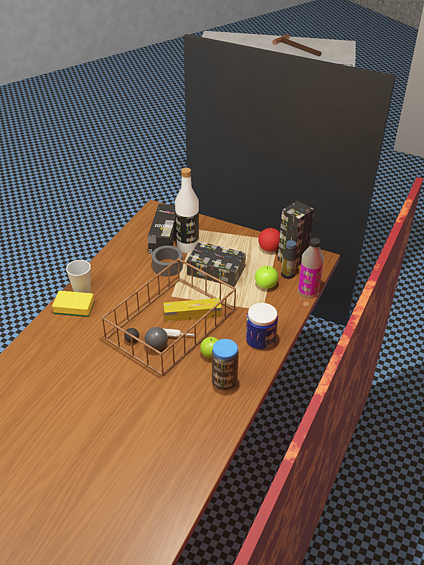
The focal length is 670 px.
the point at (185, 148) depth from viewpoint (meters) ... 3.98
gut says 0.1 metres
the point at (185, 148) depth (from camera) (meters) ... 3.98
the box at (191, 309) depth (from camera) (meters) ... 2
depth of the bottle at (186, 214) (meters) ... 2.16
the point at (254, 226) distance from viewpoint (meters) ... 2.77
